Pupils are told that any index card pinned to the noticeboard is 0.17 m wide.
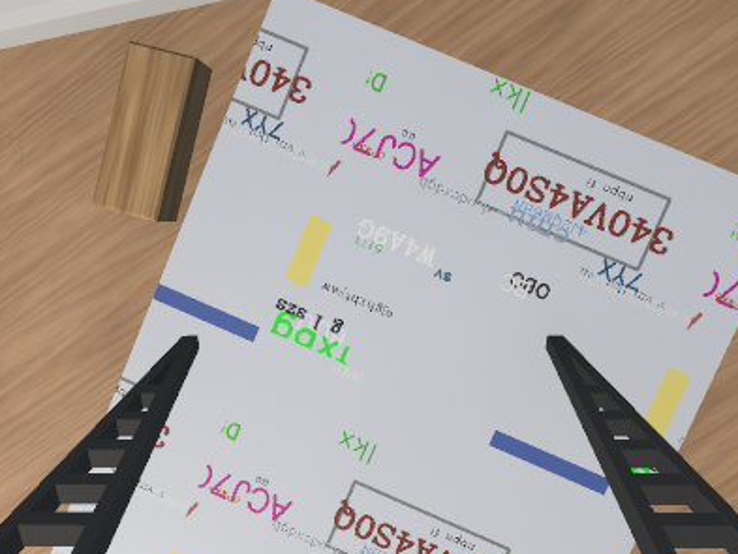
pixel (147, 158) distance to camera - 0.2 m
